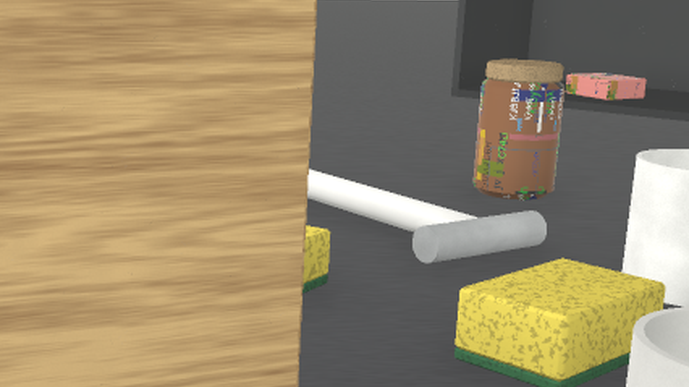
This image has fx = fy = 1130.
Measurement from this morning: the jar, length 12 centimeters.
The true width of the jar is 6.8 centimeters.
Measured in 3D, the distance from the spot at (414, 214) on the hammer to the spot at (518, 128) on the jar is 18.7 centimeters.
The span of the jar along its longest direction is 12 centimeters.
